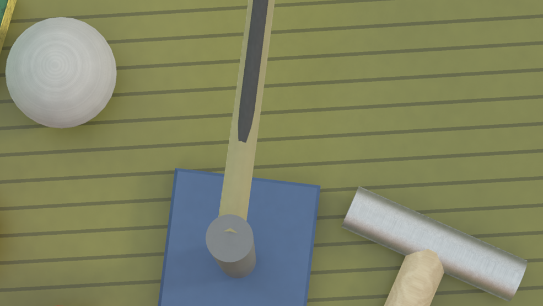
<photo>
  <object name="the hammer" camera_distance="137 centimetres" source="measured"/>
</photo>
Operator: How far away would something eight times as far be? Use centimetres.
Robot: 1096
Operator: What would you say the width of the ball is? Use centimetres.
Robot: 7.8
